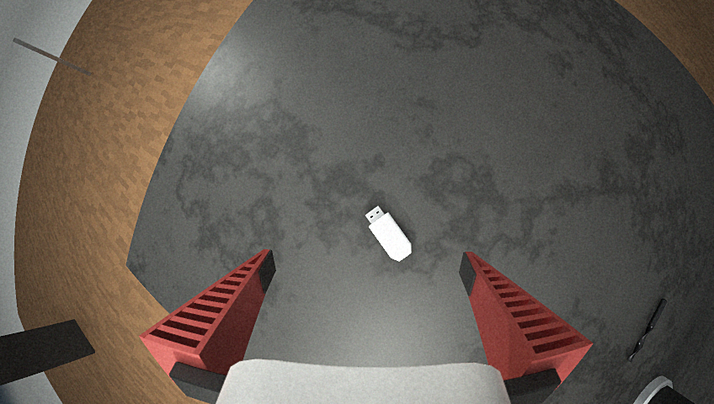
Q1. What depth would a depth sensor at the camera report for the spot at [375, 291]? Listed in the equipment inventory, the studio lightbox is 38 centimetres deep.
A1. around 23 centimetres

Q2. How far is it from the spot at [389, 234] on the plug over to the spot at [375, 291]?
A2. around 5.3 centimetres

